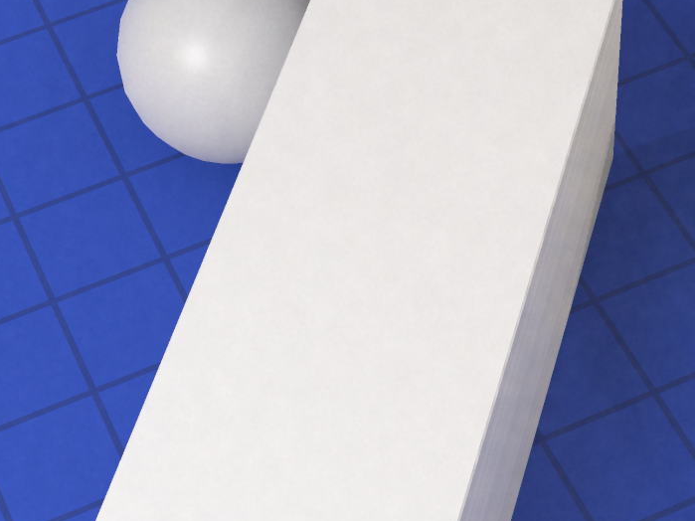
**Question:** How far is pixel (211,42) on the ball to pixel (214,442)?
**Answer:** roughly 3.7 in

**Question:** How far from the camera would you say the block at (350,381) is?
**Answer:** roughly 12.2 in

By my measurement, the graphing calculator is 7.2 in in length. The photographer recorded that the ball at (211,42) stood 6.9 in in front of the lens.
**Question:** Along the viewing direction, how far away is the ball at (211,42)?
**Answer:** 6.9 in

